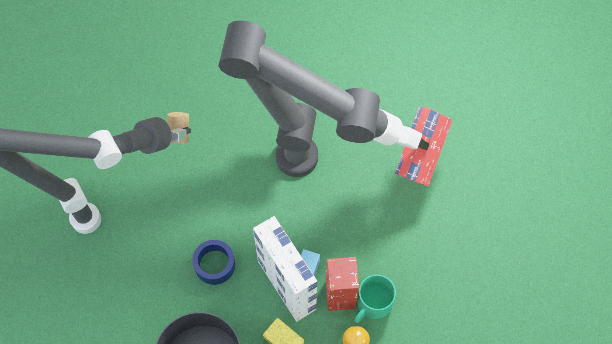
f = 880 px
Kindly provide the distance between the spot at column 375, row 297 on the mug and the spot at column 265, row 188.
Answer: Just about 0.4 meters.
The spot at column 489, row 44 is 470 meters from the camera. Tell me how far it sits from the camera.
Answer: I think there's been a mix-up: it looks like 2.48 meters, not 470 meters.
